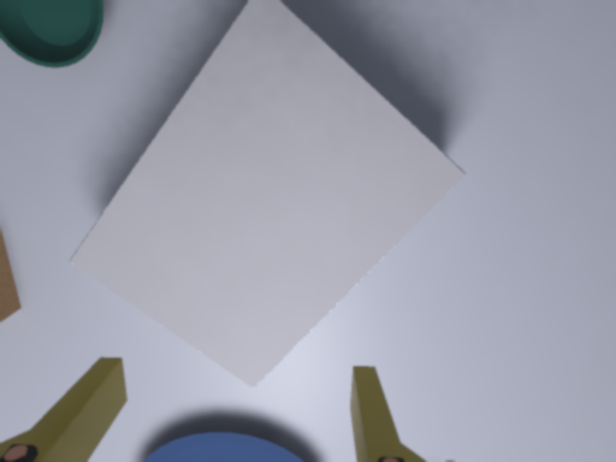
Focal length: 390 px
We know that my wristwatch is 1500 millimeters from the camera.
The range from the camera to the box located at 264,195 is 250 millimeters.
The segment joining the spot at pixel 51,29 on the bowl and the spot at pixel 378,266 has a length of 291 millimeters.
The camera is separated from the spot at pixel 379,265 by 318 millimeters.
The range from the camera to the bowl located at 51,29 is 266 millimeters.
